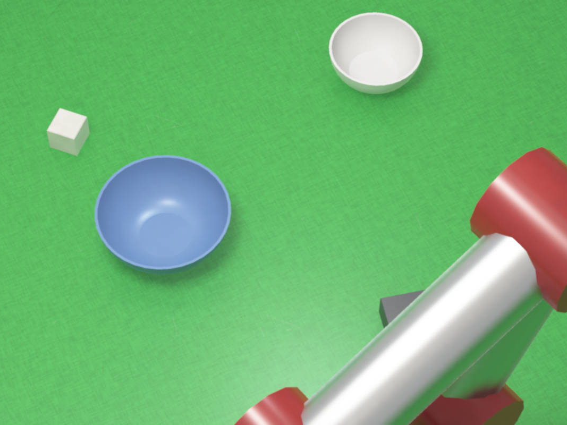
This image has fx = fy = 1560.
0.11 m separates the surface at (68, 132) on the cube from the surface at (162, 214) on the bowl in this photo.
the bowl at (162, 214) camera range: 1.32 m
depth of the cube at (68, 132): 1.33 m
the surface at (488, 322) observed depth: 0.95 m
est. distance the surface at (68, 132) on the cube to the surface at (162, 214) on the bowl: 0.11 m
